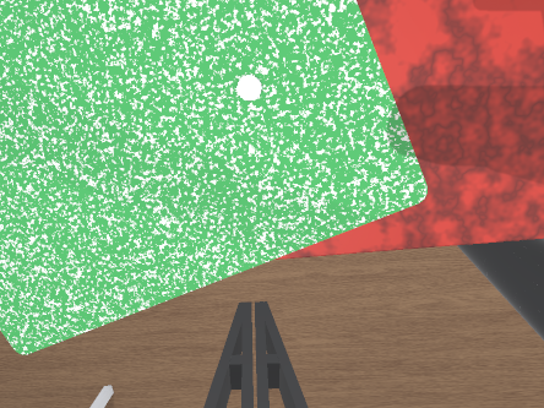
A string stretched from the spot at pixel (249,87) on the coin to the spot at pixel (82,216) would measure 8.8 inches.
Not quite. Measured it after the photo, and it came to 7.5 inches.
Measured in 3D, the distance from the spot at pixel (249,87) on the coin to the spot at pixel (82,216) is 7.5 inches.
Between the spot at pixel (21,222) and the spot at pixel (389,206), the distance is 13 inches.
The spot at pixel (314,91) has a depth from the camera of 11.7 inches.
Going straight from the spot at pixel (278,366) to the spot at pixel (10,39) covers 13.9 inches.
